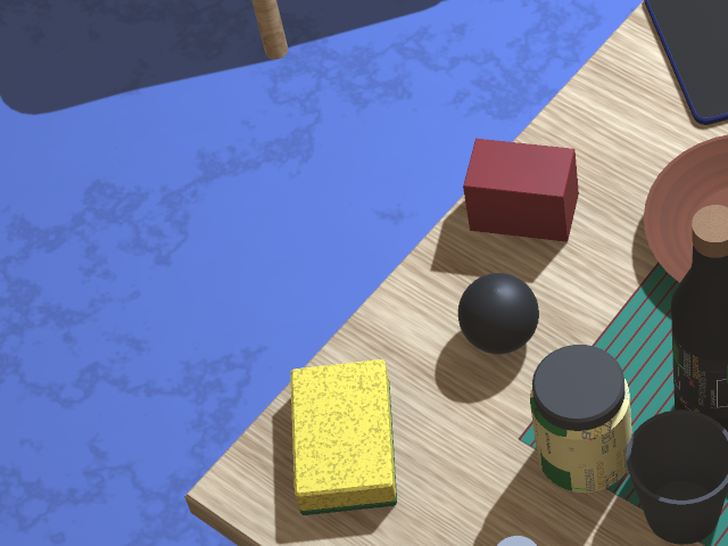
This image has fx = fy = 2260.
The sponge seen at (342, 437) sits 1.63 metres from the camera.
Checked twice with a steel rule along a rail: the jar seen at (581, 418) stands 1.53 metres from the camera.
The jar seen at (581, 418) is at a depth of 1.53 metres.
